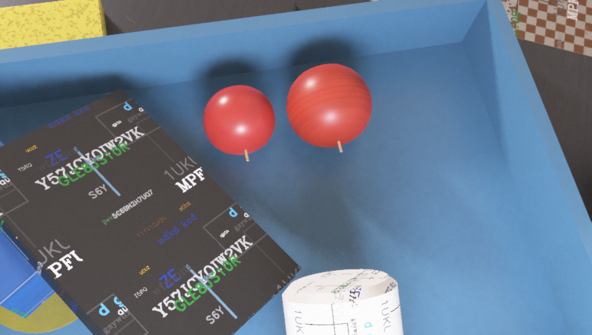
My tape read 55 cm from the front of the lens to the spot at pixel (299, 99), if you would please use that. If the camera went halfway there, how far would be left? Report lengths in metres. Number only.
0.275
